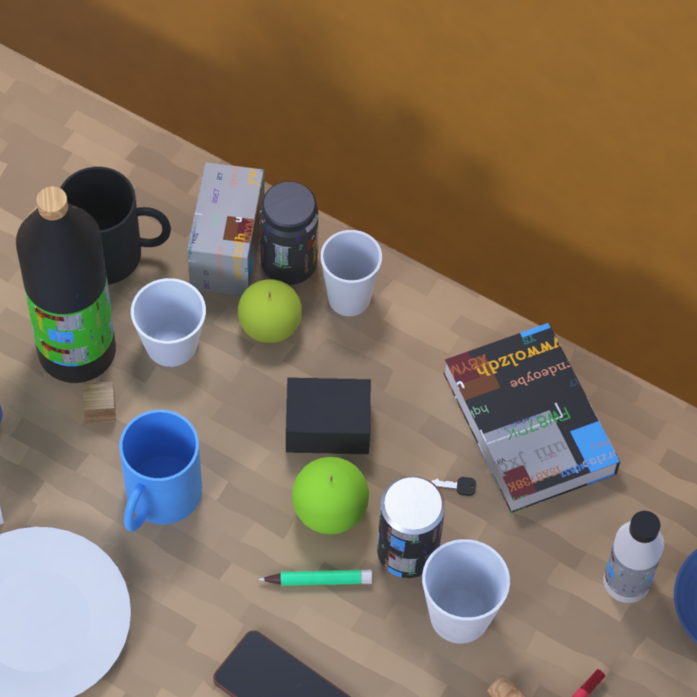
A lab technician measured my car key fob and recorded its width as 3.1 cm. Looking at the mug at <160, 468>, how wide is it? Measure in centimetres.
8
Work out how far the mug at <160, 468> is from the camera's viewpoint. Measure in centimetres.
250
